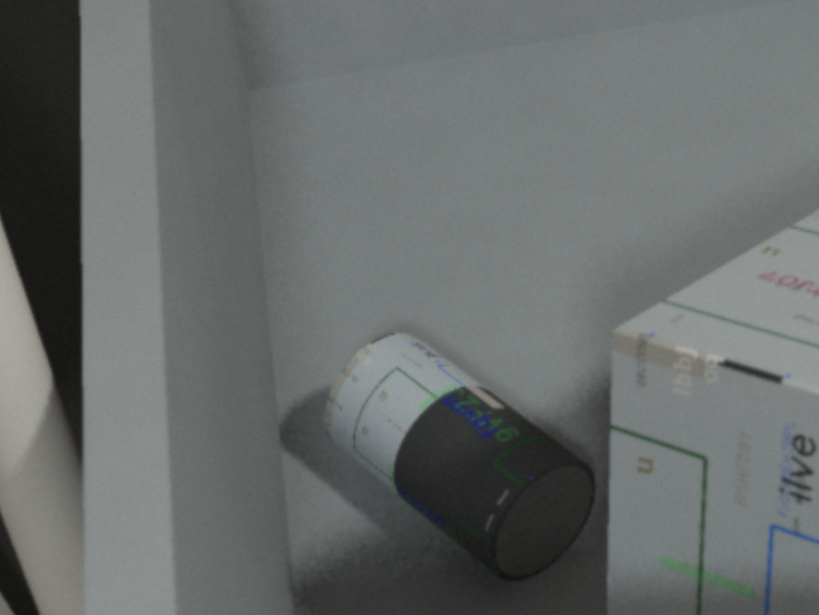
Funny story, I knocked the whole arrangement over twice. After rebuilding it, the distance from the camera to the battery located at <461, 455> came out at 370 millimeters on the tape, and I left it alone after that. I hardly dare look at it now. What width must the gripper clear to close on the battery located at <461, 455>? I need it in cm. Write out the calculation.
Distance from the camera = 37.0 cm (your figure)
Endpoints: (418, 509), (499, 400)
Size in pixels = √((499 − 418)² + (509 − 400)²) = 136 px
Focal length ≈ 2180 px
True size = distance from the camera × size in pixels / focal length = 37.0 × 136 / 2180 = 2.3 cm
